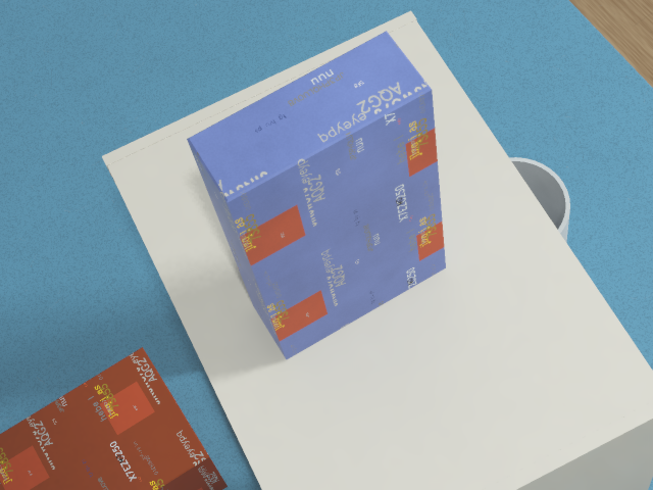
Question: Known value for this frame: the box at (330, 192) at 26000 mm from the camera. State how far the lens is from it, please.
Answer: That 26000 mm doesn't fit this picture. I'd estimate 526 mm.

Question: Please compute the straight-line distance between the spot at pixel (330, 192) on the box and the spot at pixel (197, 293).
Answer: 152 mm

